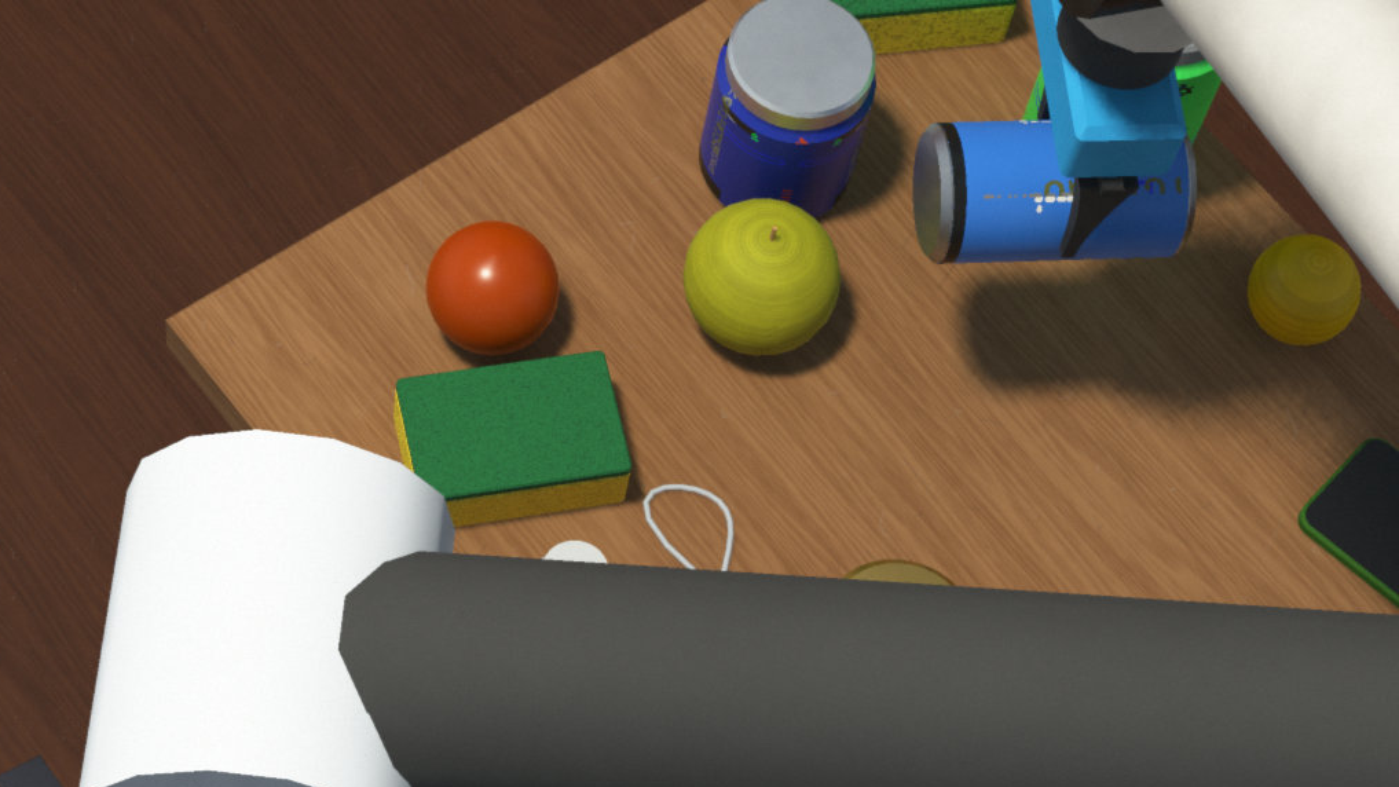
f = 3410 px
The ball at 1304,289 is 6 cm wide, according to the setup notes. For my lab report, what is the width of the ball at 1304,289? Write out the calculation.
Physical size = 6.0 cm (given)
So the width is 6.0 cm.
